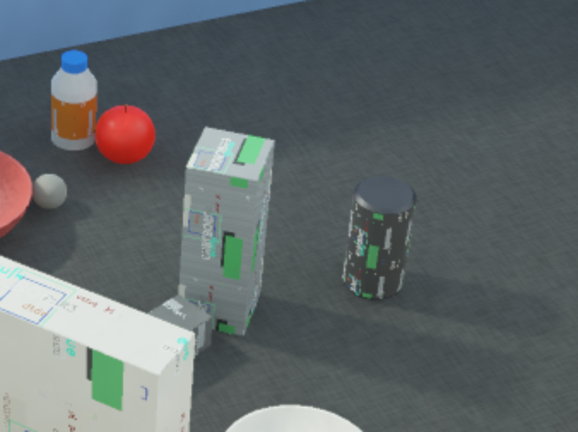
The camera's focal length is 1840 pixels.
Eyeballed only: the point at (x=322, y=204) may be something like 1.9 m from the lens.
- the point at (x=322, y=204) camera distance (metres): 2.12
